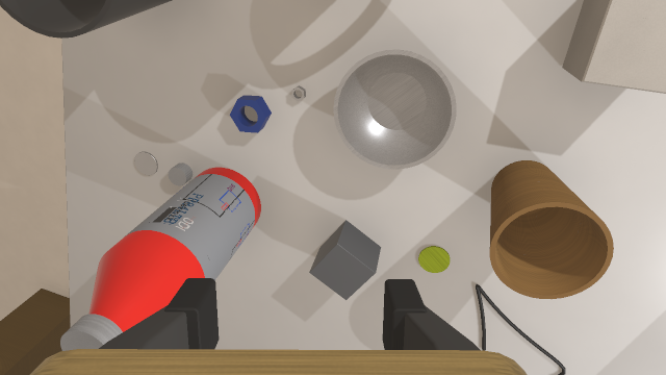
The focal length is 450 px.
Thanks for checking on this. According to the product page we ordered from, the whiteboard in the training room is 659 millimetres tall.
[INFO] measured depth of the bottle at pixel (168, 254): 276 millimetres
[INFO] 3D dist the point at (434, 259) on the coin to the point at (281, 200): 139 millimetres
